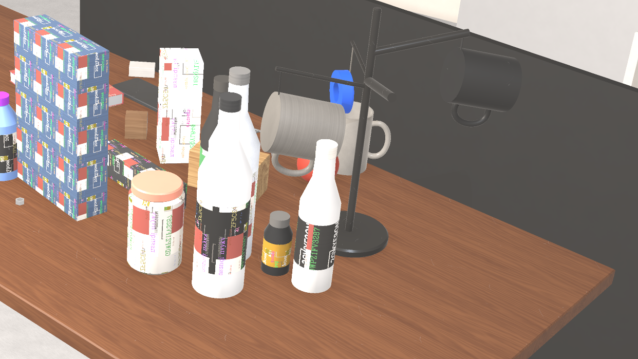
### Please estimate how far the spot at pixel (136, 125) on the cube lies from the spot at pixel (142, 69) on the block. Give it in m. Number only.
0.29

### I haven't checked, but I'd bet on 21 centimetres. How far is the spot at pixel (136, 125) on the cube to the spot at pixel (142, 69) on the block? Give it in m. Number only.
0.29

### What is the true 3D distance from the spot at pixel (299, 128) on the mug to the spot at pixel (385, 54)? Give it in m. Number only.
0.78

